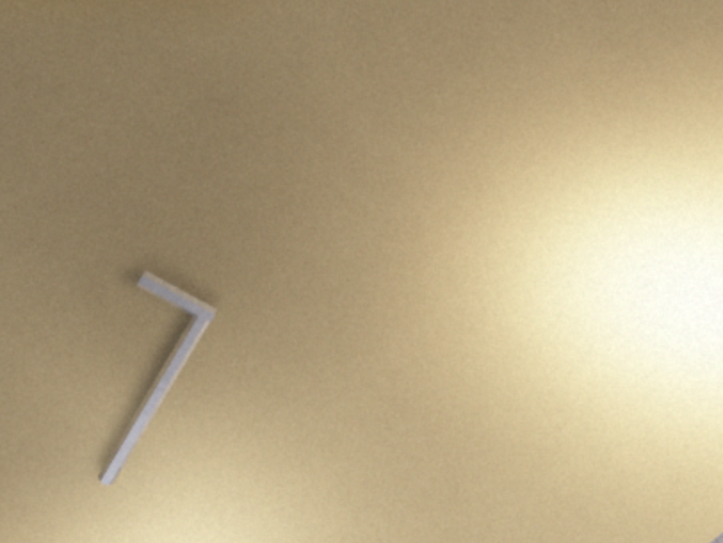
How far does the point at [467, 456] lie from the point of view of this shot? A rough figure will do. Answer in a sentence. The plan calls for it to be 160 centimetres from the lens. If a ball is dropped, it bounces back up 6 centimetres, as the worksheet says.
I'd say 19 centimetres.
